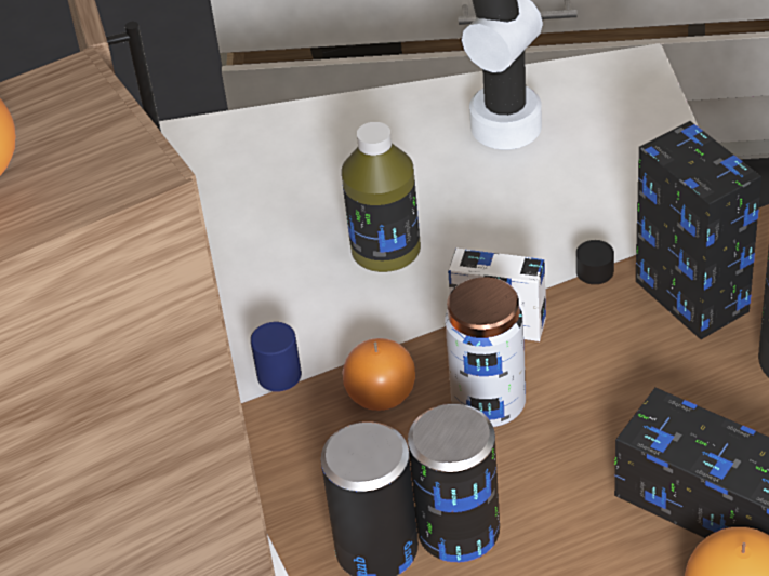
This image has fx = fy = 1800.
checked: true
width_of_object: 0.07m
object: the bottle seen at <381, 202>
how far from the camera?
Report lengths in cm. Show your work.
Real size = 7.0 cm (from the question)
Opposite edges: (343, 200), (416, 193)
Size in pixels = √((416 - 343)² + (200 - 193)²) = 73 px
Distance from the camera = focal length · real size / size in pixels = 1800 · 7.0 / 73 = 172.6 cm
